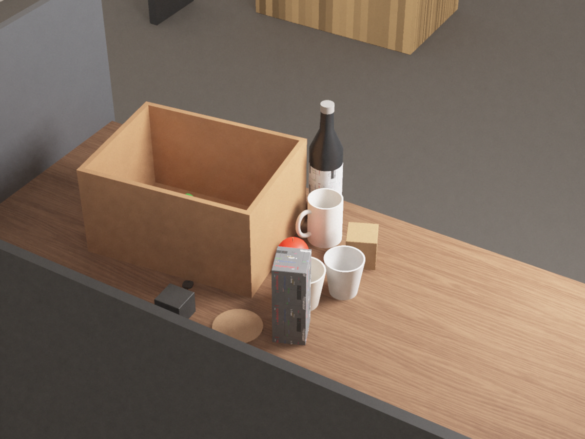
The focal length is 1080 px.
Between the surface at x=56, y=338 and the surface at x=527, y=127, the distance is 2.76 meters.
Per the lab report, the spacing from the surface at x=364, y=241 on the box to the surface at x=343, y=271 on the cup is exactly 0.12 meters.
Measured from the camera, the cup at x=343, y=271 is 2.13 meters away.
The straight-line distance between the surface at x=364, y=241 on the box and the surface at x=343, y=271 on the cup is 0.12 meters.
